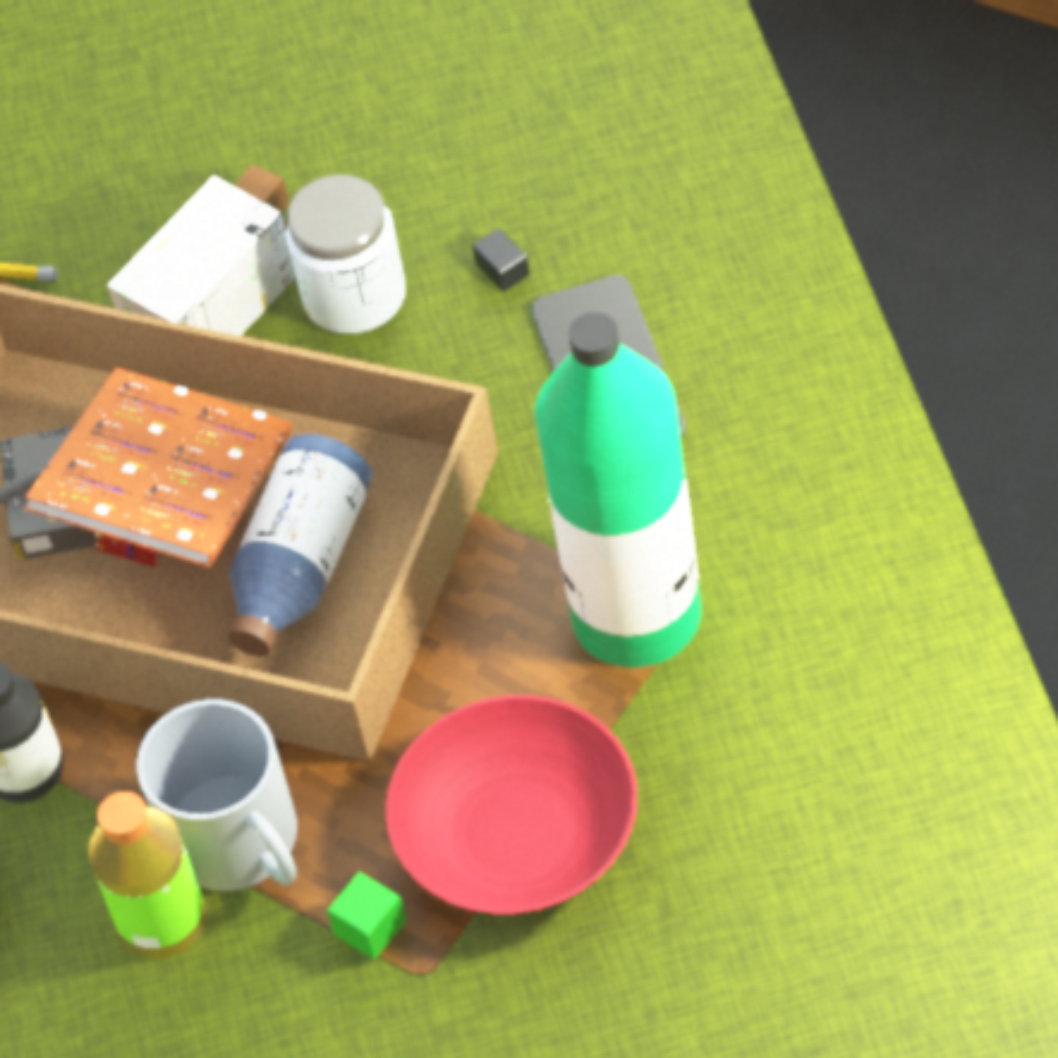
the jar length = 0.11 m.
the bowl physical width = 0.16 m.
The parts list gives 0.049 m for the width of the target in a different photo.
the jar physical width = 0.07 m.
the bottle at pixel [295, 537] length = 0.16 m.
